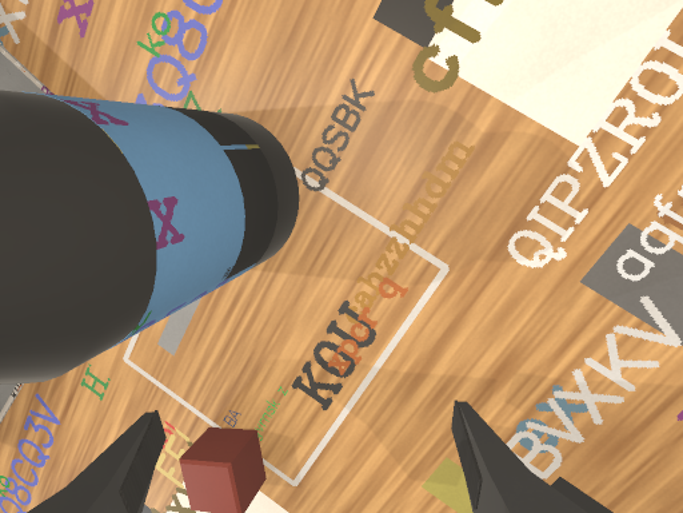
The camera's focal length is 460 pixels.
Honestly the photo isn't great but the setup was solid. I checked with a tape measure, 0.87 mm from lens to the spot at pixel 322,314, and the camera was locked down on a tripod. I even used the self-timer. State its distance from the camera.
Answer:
Roughly 139 mm. The 0.87 mm figure must have the wrong number or unit.
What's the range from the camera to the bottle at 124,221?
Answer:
67 mm
